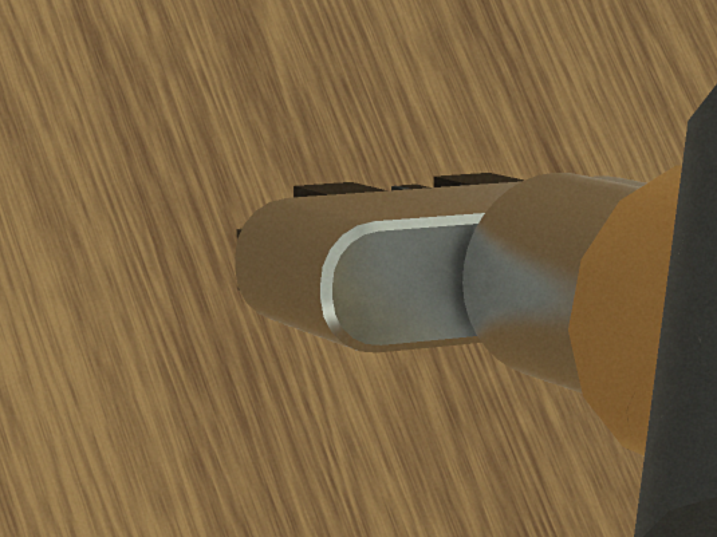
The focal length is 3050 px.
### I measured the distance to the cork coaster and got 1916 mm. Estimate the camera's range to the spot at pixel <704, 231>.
600 mm

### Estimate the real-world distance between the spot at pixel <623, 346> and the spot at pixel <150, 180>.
591 mm

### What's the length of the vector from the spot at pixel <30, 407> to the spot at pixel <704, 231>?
597 mm

